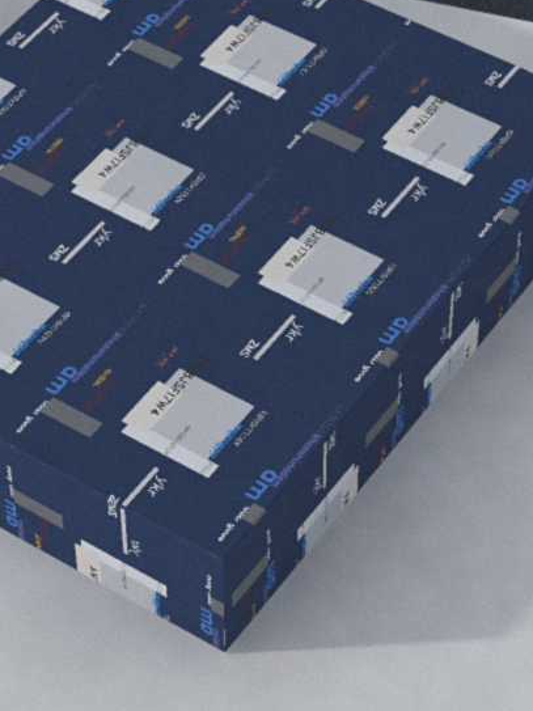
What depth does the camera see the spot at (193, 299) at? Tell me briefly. The spot at (193, 299) has a depth from the camera of 95.4 cm.
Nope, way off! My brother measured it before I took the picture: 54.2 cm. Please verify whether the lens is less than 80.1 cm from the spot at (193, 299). yes
